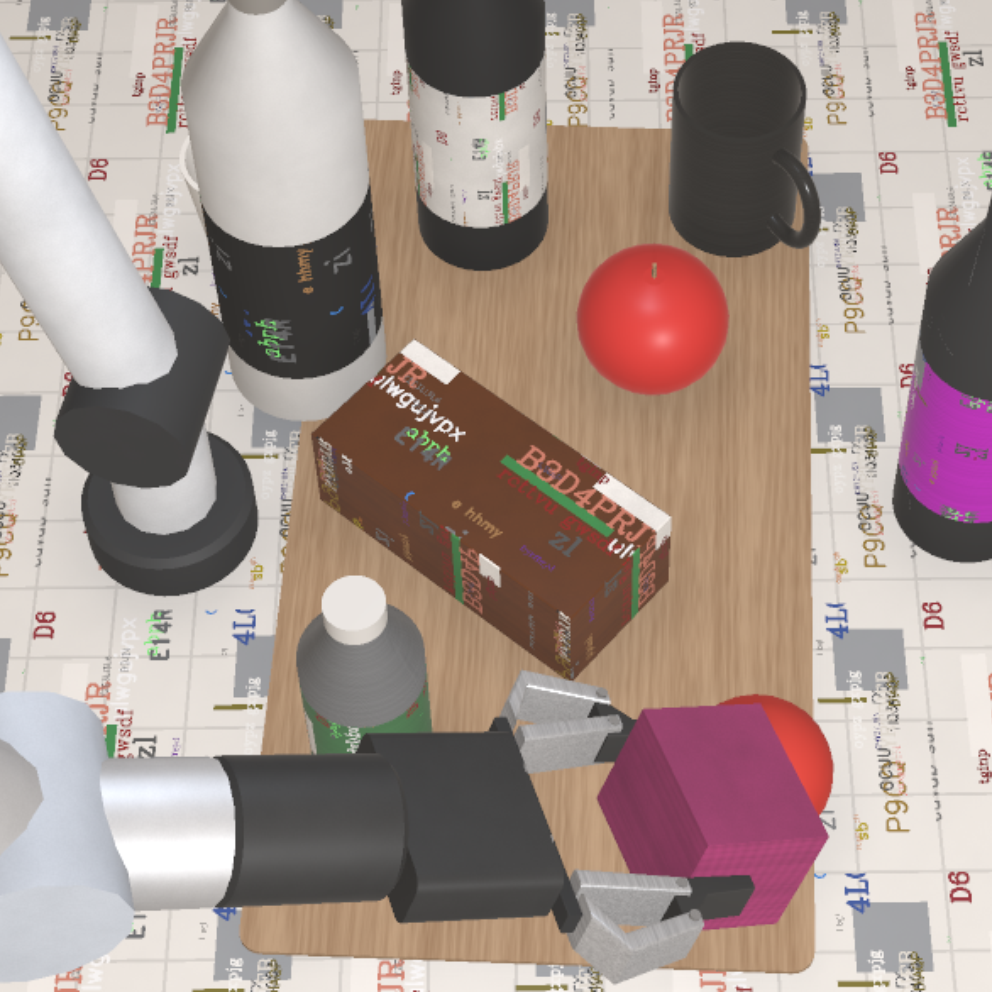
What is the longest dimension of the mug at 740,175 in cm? About 12.3 cm
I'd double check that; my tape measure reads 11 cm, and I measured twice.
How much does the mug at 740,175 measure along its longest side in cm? 11 cm
